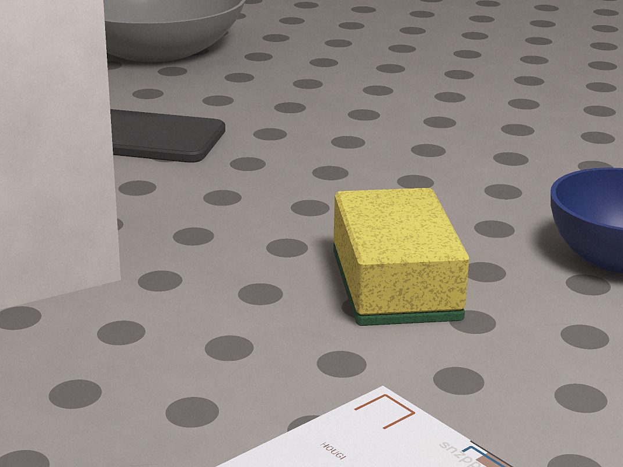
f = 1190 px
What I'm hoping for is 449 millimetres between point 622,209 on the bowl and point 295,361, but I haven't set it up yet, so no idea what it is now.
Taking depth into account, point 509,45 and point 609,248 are 459 millimetres apart.
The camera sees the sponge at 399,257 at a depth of 615 millimetres.
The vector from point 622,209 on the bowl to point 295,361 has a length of 250 millimetres.
